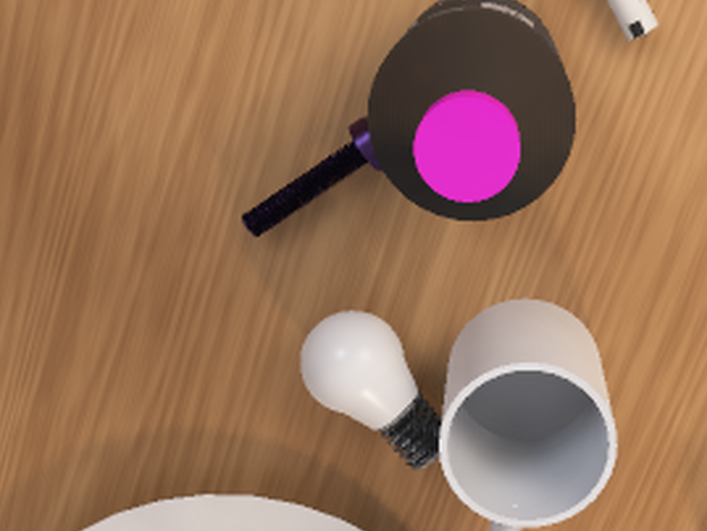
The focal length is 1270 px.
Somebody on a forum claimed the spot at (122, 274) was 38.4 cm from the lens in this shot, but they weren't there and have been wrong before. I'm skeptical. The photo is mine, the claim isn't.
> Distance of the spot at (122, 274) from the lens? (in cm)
The depth is 57.7 cm.
